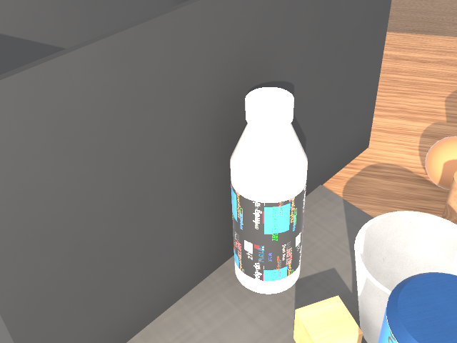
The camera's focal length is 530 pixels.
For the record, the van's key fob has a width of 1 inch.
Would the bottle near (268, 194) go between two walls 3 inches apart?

Yes

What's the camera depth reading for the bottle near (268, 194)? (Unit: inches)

13.3

